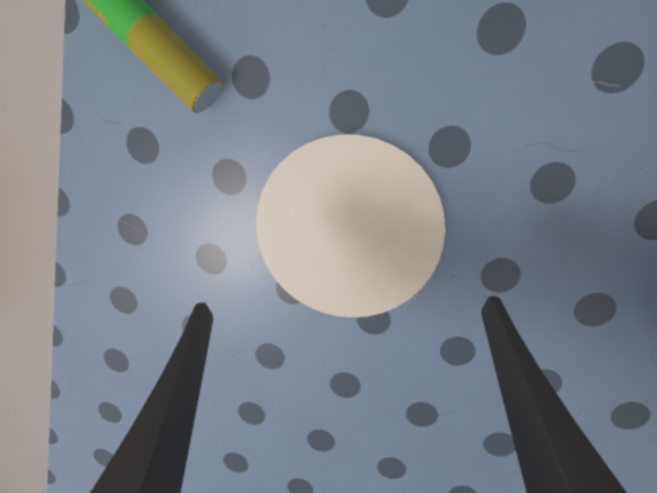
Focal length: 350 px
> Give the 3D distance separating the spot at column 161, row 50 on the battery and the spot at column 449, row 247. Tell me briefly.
They're about 17 cm apart.
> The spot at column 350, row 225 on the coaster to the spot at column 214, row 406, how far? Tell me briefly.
~17 cm
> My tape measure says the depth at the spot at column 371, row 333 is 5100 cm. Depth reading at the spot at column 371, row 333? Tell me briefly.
5100 cm can't be right. It looks like about 22 cm.
